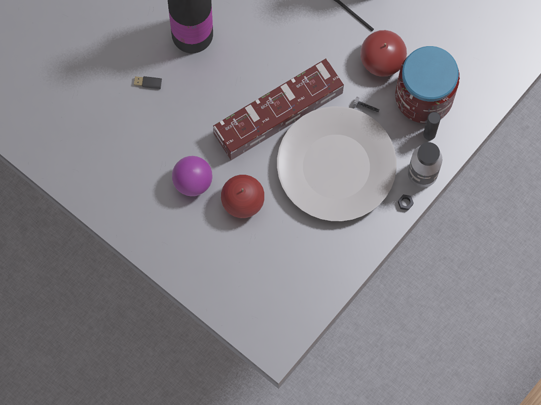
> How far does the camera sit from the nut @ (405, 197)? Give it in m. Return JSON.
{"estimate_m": 2.86}
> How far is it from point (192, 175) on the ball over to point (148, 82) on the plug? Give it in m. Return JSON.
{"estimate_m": 0.17}
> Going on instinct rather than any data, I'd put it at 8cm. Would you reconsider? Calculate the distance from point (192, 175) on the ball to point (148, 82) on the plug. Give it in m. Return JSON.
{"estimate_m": 0.17}
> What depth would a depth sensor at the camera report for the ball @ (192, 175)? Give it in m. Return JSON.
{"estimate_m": 2.82}
